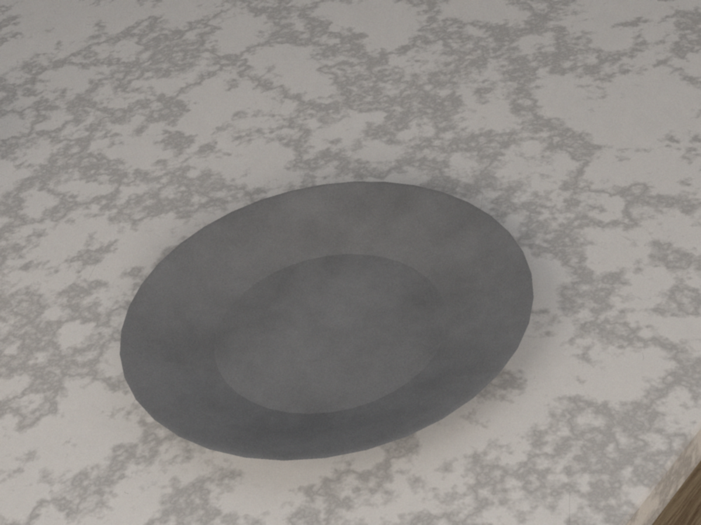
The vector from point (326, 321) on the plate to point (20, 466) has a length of 0.196 metres.
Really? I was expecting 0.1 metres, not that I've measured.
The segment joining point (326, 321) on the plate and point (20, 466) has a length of 0.196 metres.
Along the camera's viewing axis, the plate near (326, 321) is 0.719 metres out.
